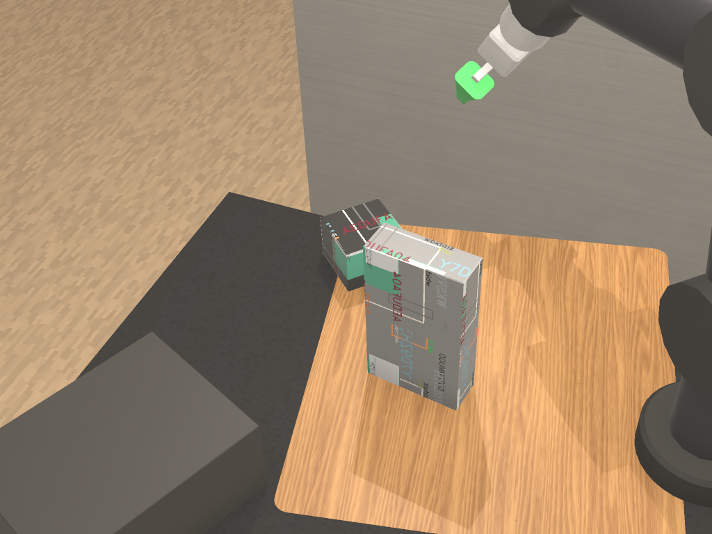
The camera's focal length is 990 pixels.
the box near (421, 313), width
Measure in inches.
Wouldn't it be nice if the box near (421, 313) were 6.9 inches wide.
4.1
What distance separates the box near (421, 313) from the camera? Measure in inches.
33.9
